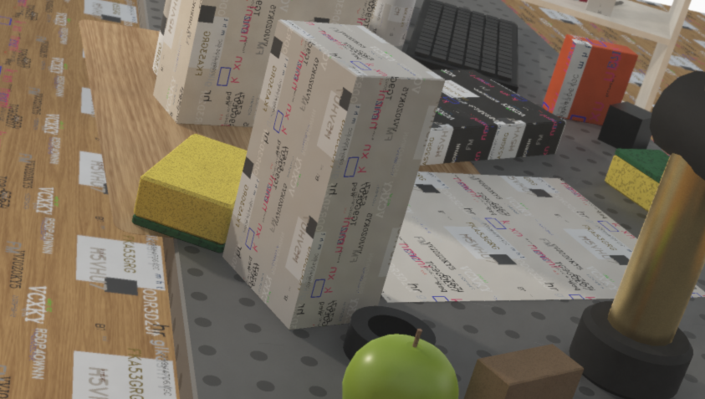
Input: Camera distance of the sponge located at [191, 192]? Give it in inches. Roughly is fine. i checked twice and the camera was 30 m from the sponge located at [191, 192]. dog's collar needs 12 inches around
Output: 30 m can't be right. It looks like about 30 inches.
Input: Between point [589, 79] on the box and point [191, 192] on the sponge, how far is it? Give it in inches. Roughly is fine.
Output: 24 inches
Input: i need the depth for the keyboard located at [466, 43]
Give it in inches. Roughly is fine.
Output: 55 inches
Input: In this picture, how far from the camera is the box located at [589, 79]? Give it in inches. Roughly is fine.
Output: 49 inches
